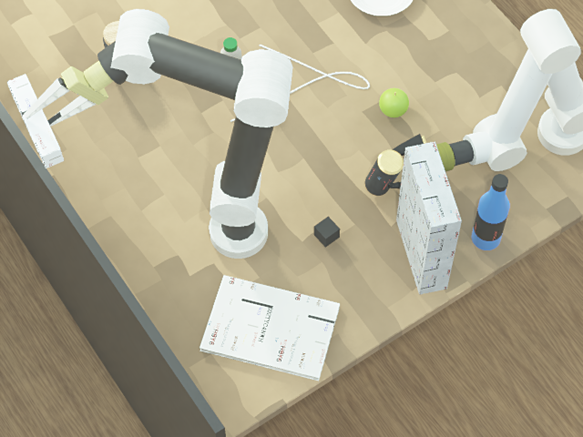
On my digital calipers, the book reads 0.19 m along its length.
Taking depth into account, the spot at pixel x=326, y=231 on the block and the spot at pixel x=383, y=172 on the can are 0.14 m apart.
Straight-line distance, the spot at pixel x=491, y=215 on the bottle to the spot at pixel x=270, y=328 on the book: 0.38 m.
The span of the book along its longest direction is 0.19 m.
